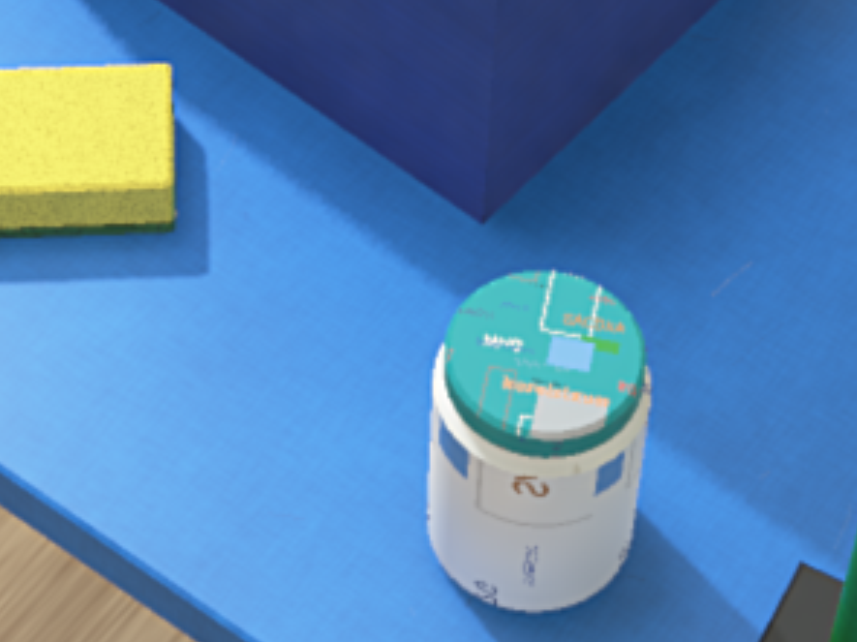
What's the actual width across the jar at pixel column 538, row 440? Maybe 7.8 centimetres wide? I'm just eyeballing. 7 centimetres.
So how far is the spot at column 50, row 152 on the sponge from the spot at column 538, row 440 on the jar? 26.2 centimetres.
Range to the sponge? 116.6 centimetres.
